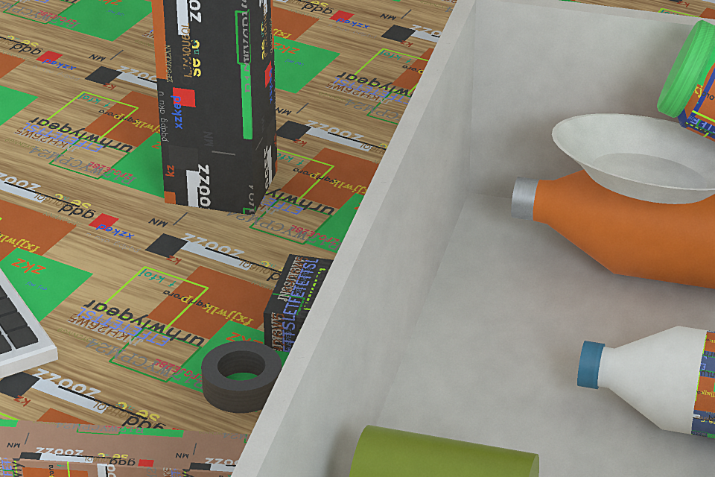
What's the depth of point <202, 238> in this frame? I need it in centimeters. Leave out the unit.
146
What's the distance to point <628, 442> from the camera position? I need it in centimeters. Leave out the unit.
127
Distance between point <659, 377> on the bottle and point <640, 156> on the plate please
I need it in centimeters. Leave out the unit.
20
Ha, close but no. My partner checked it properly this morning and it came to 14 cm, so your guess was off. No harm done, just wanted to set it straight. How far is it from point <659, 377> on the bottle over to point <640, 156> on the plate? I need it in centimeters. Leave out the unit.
14
